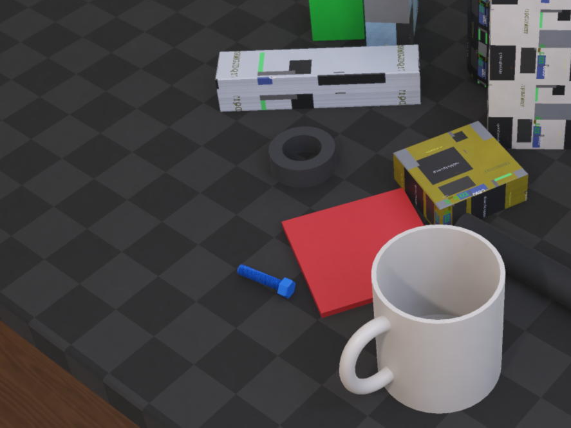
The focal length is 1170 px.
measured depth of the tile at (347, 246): 87.6 cm
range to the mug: 72.3 cm
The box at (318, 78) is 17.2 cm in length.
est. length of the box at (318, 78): 17.2 cm
